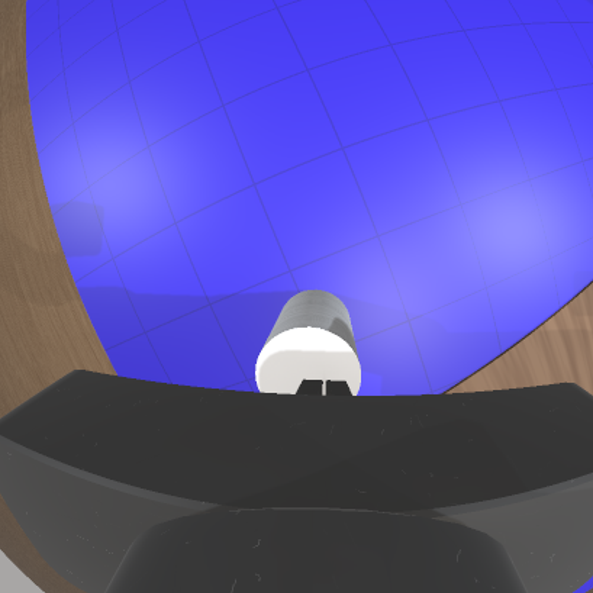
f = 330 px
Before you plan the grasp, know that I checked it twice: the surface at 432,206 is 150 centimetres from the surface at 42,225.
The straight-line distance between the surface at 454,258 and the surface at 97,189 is 25.9 centimetres.
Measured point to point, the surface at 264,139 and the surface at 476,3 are 19.6 centimetres apart.
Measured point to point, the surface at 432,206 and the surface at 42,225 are 150 centimetres apart.
